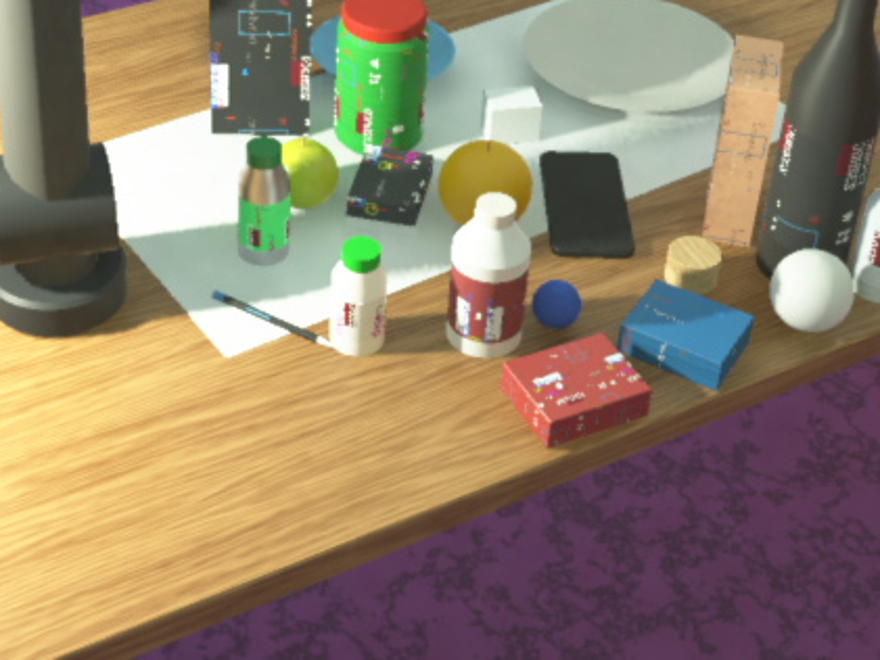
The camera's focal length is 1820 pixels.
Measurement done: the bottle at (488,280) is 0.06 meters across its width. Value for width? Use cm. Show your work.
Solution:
True span: about 6.0 cm (from the question)
There's nothing to calculate: the width is 6.0 cm.
